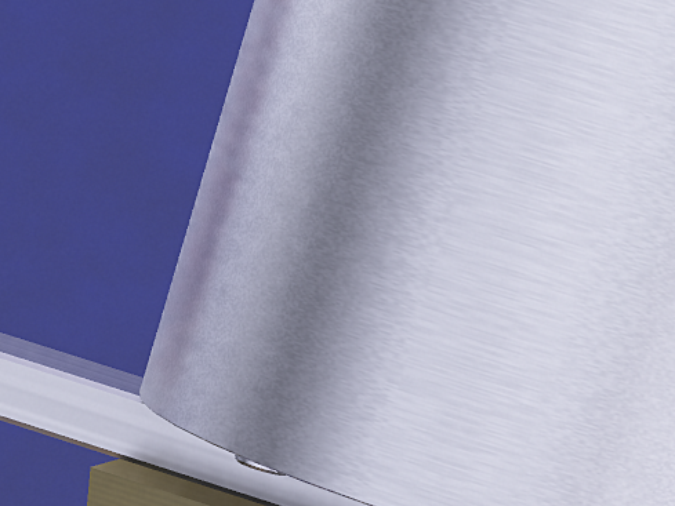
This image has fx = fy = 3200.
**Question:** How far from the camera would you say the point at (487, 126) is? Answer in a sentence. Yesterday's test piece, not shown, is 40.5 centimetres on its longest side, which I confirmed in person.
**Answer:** The distance between the lens and the point at (487, 126) is 25.9 centimetres.

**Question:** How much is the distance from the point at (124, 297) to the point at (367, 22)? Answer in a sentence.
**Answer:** The vector from the point at (124, 297) to the point at (367, 22) has a length of 159.8 centimetres.

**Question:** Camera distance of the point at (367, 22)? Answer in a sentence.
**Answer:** The camera is separated from the point at (367, 22) by 26.6 centimetres.

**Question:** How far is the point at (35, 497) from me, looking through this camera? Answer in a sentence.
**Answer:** Relative to the camera, the point at (35, 497) sits at a depth of 178.4 centimetres.

